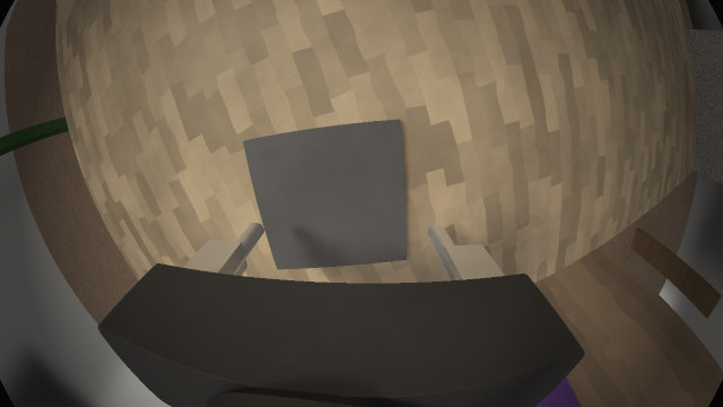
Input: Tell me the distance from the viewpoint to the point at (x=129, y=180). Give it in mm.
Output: 171
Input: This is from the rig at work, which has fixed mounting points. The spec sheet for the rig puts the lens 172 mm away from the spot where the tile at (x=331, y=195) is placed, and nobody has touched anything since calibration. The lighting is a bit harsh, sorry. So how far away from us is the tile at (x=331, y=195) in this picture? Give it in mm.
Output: 172
